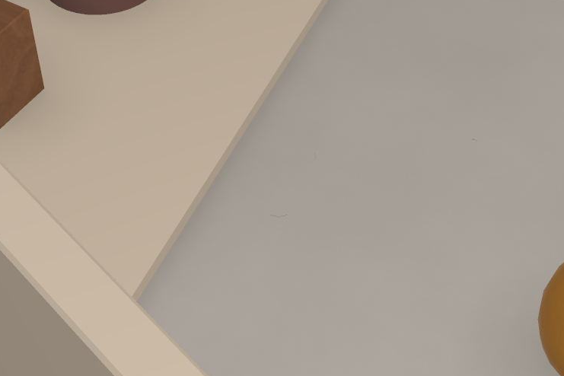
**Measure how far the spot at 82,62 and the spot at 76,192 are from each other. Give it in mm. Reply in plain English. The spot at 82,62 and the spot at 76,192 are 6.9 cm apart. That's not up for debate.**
It's 69 mm, as stated.

